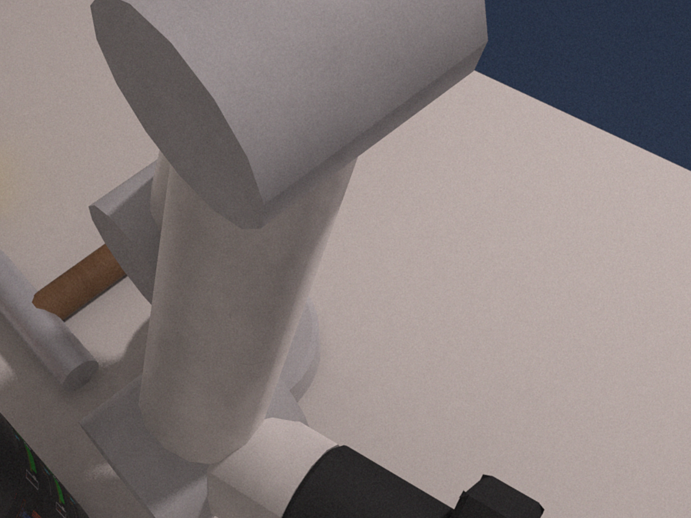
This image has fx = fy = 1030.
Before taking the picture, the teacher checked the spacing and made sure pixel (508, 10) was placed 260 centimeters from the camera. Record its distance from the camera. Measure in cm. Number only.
260
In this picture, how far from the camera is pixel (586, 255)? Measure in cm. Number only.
97
